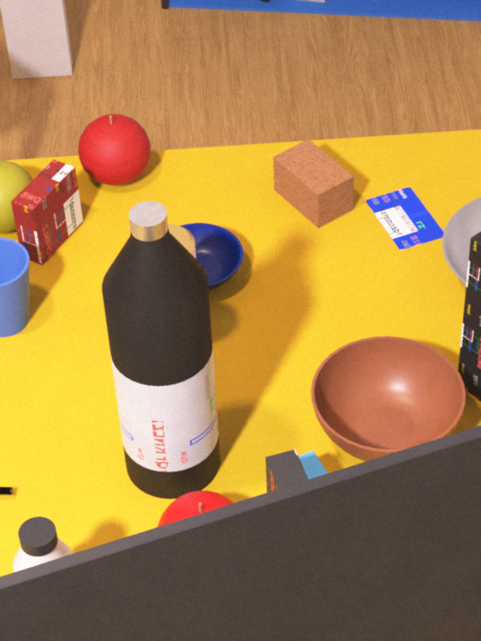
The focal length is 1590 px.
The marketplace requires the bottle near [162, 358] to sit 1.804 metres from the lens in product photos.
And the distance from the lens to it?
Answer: 1.316 metres.
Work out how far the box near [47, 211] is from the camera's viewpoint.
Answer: 1.64 metres.
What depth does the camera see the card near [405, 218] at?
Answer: 1.7 metres.
